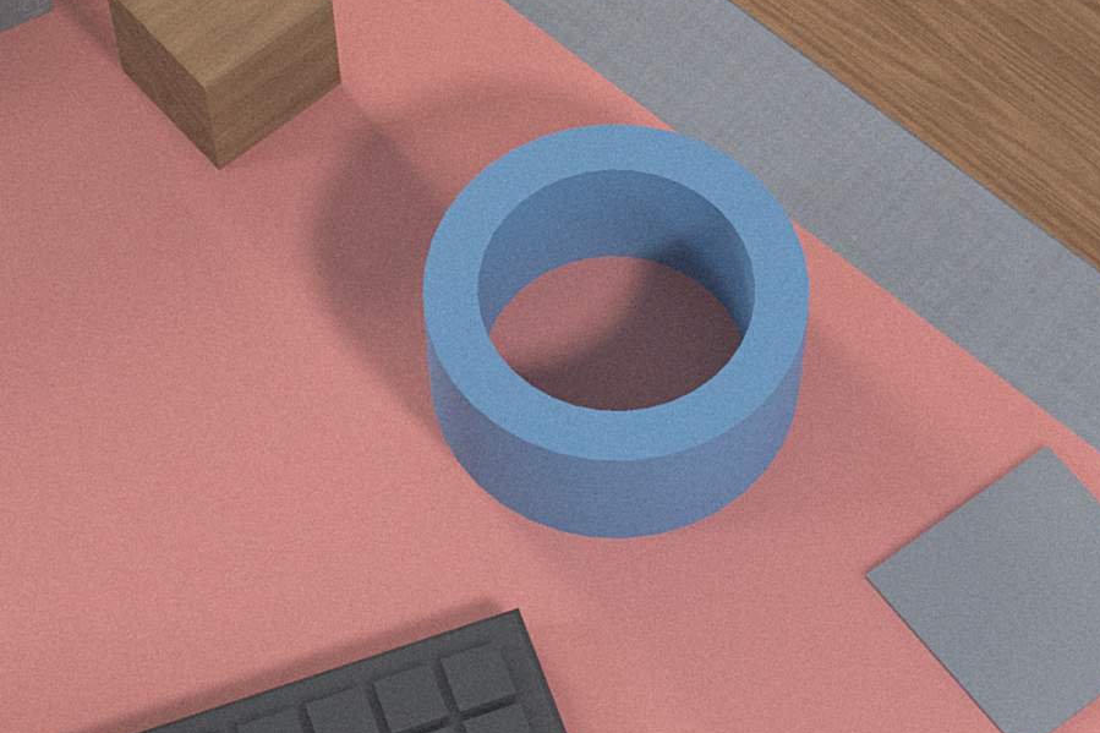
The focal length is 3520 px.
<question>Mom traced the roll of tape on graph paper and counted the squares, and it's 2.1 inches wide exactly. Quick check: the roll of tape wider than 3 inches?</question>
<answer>no</answer>
